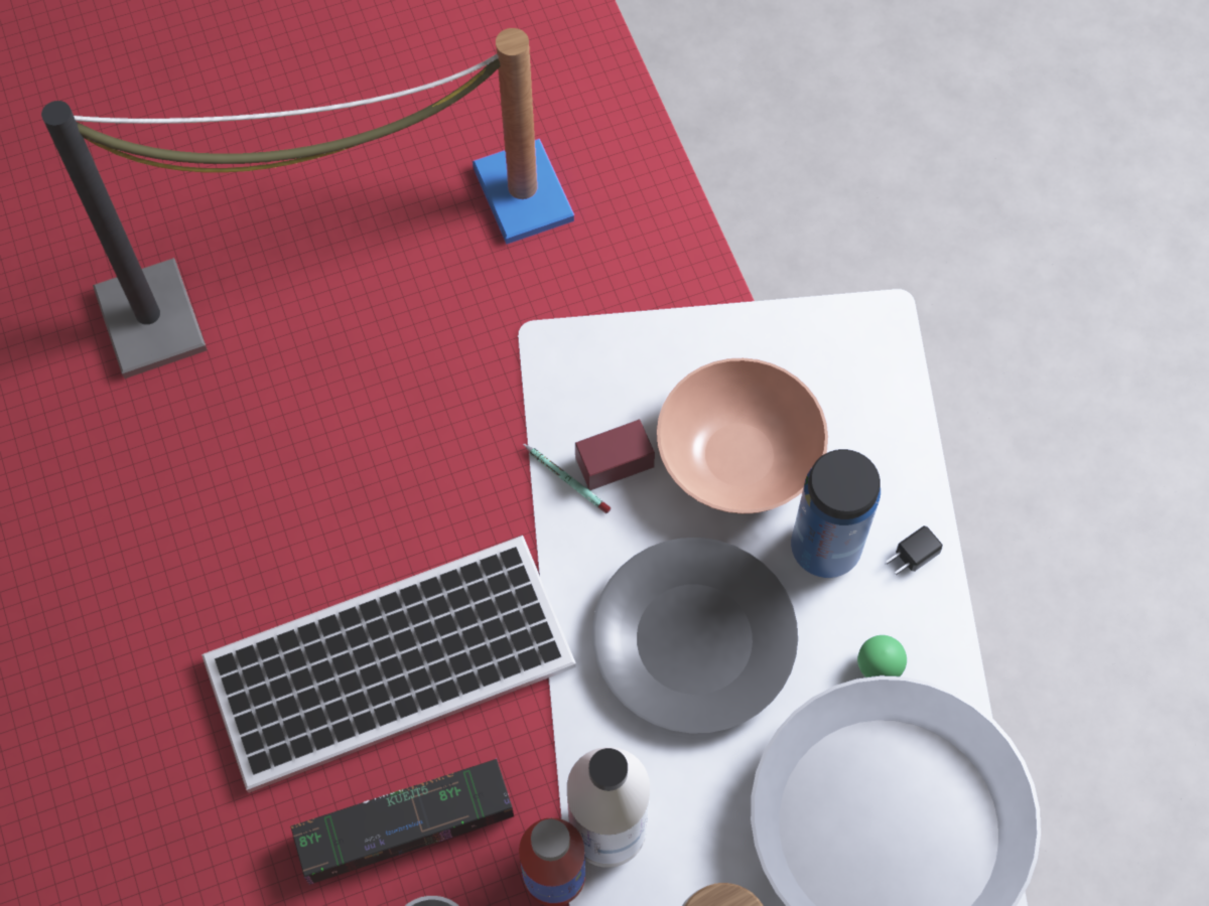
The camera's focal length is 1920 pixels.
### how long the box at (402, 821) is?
0.18 m, roughly.

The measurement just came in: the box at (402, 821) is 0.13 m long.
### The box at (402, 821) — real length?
It's 0.13 m long.

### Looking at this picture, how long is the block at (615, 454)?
It's 0.05 m long.

